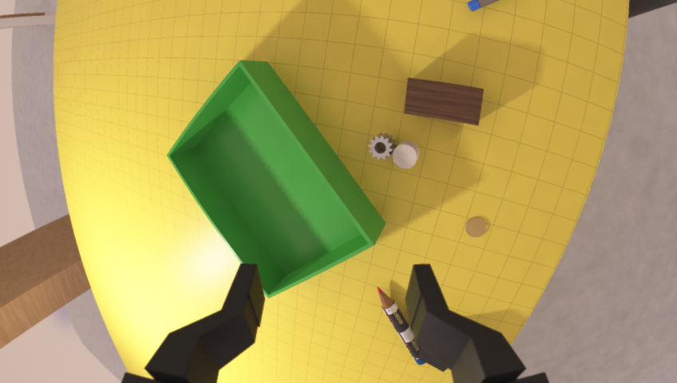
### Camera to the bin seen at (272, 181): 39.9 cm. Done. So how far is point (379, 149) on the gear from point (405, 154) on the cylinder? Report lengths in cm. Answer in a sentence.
I get 3.3 cm.

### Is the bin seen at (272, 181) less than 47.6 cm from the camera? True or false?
True

